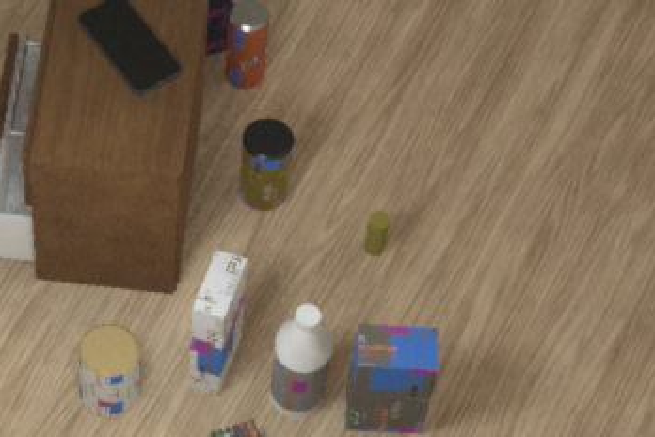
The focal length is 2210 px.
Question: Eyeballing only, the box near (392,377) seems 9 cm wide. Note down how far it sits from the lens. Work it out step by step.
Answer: Actual size ≈ 10.0 cm
Endpoints: (349, 376), (434, 381)
Apparent size = √((434 - 349)² + (381 - 376)²) = 85 px
Depth = focal length × actual size / apparent size = 2210 × 10.0 / 85 = 260.0 cm
